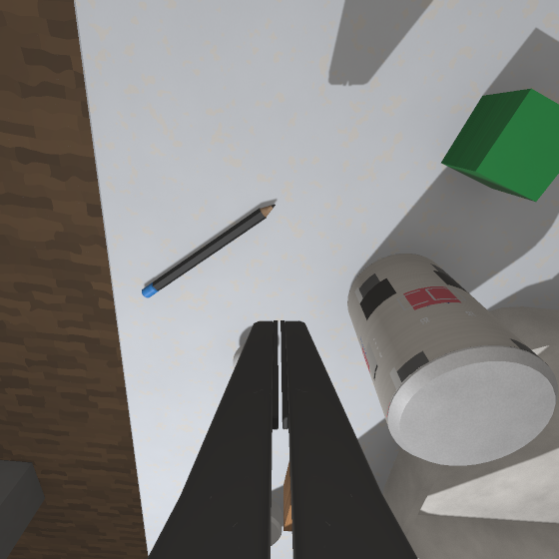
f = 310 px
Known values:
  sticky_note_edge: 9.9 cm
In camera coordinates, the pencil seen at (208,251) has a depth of 21.4 cm.
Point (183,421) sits 30.1 cm from the camera.
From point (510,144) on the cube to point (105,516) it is 218.1 cm.
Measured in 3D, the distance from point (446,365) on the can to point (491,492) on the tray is 33.4 cm.
